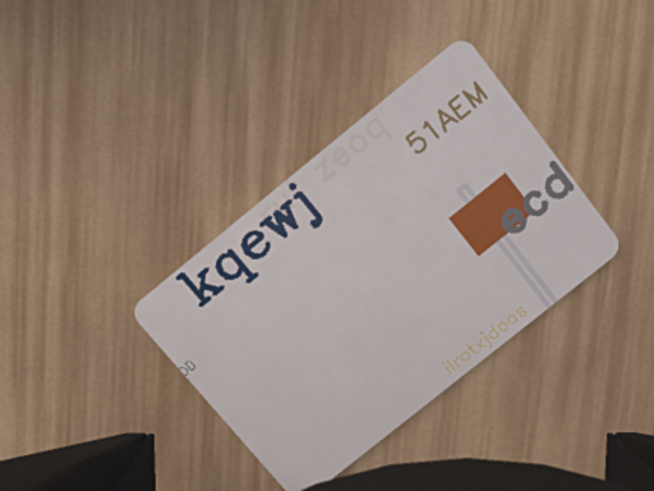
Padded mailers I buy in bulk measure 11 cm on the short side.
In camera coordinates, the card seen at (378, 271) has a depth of 11 cm.
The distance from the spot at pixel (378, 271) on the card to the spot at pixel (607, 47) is 6 cm.
